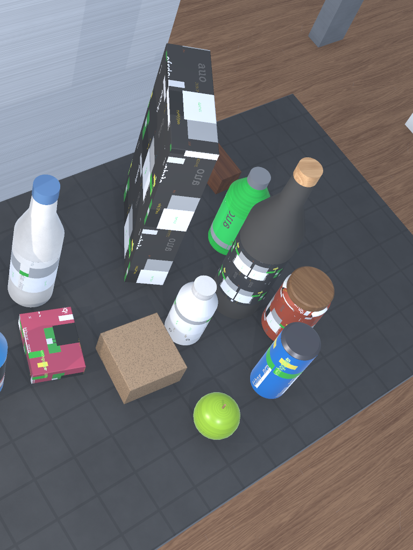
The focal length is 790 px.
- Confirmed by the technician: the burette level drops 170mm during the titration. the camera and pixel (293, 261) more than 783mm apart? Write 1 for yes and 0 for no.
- 1
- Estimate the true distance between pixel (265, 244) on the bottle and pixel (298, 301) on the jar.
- Approximately 104mm.
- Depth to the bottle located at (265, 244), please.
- It's 973mm away.
